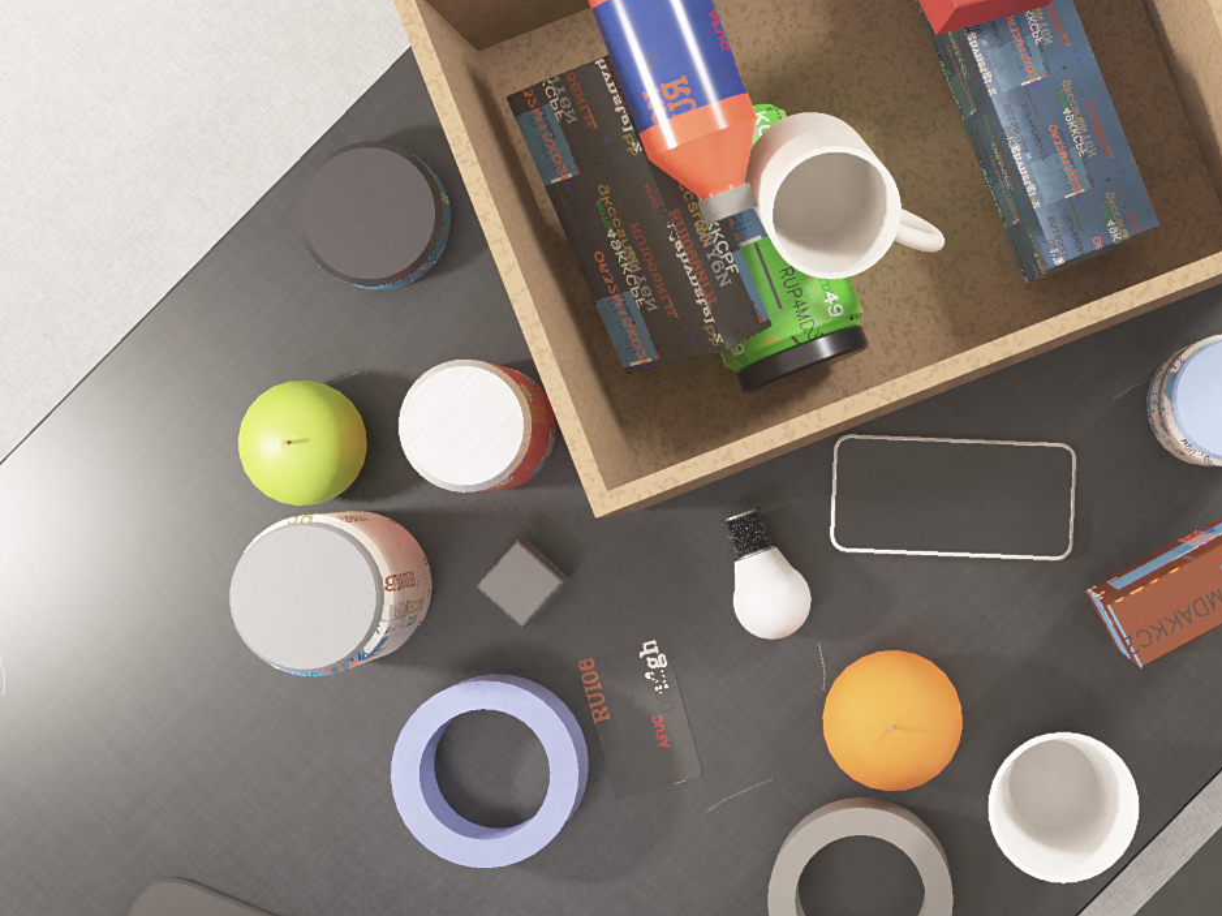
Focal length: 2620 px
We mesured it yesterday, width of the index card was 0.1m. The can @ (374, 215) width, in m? 0.09m wide.
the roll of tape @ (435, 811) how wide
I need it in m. Somewhere near 0.11m.
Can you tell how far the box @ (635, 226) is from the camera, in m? Estimated at 1.46m.
